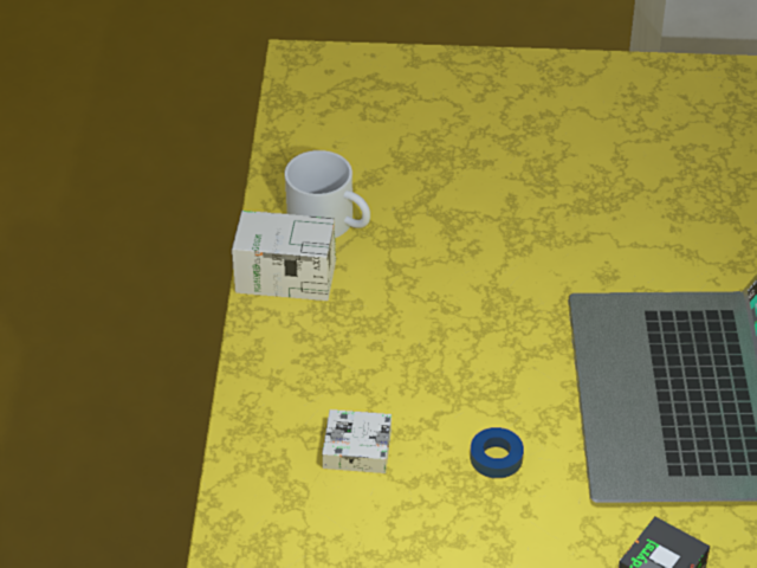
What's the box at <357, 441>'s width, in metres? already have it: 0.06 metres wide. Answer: 0.06 metres
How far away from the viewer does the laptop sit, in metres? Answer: 1.86 metres
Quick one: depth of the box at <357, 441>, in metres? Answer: 1.8 metres
